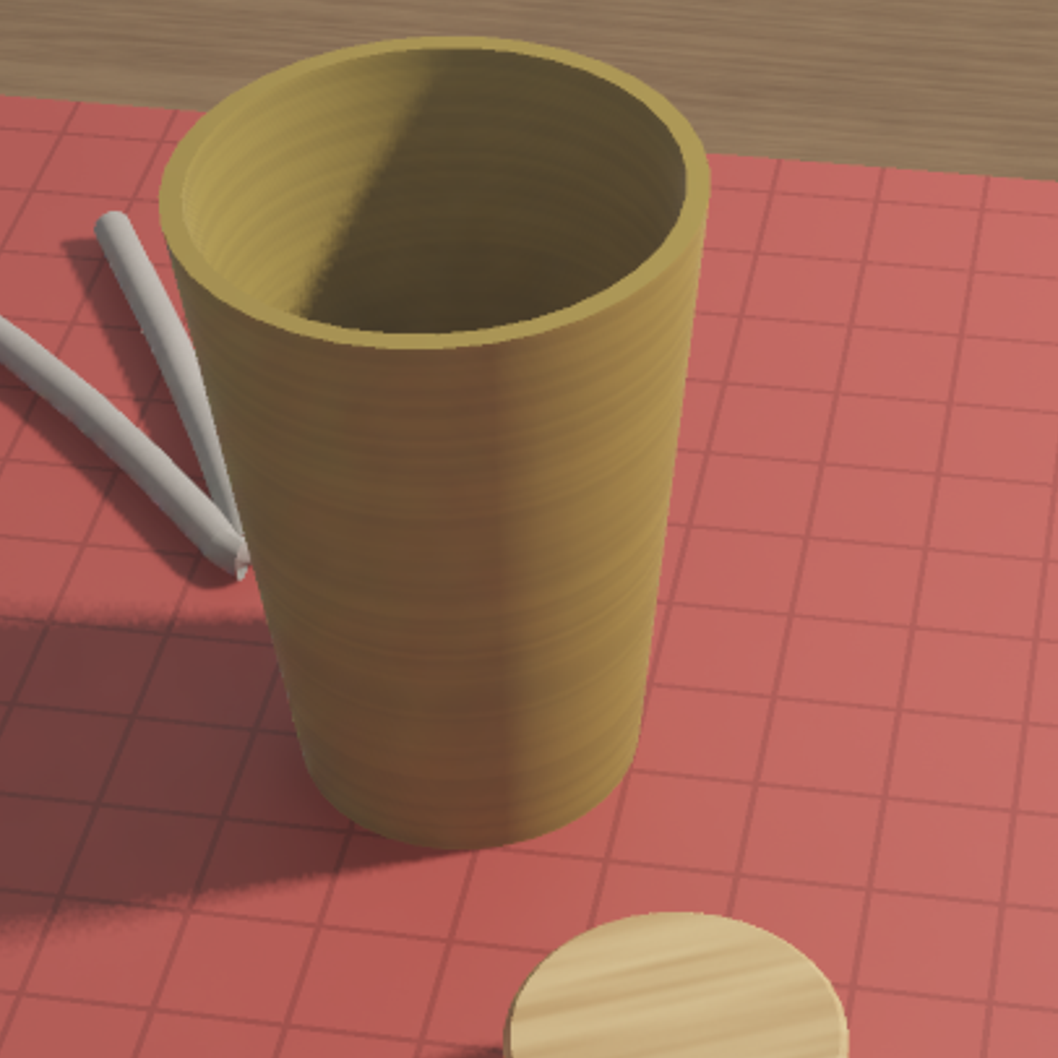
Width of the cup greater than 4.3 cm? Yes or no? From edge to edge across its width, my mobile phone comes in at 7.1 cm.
Yes
